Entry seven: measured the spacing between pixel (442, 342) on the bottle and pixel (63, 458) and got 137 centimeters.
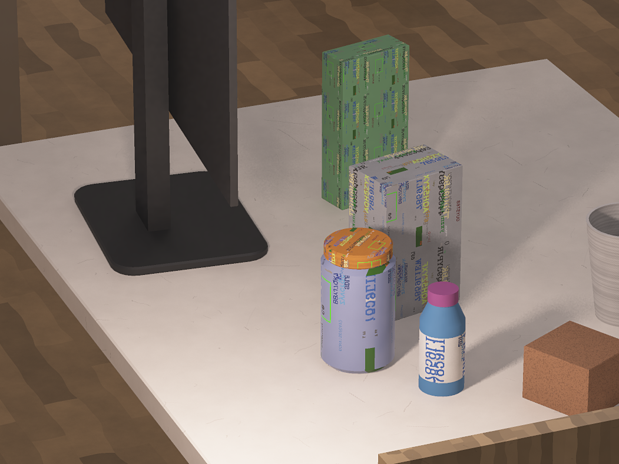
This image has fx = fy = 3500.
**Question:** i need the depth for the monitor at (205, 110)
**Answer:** 371 centimeters

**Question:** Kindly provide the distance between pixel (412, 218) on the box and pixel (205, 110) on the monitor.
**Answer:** 25 centimeters

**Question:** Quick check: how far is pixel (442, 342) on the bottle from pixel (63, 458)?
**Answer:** 137 centimeters

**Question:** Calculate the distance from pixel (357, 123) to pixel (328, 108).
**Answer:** 4 centimeters

